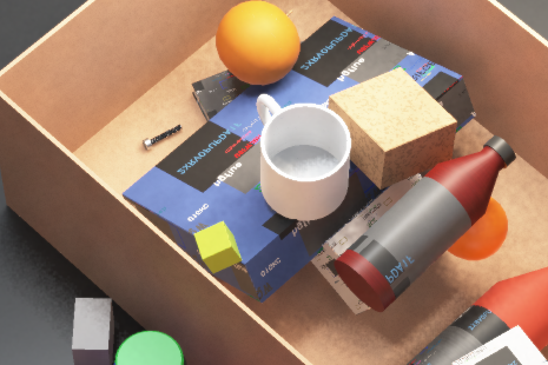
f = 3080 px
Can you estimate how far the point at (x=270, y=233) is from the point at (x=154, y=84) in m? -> 0.3 m
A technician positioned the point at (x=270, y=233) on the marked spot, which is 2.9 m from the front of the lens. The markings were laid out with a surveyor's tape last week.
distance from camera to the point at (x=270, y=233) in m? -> 2.9 m
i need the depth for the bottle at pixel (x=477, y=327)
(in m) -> 2.9 m
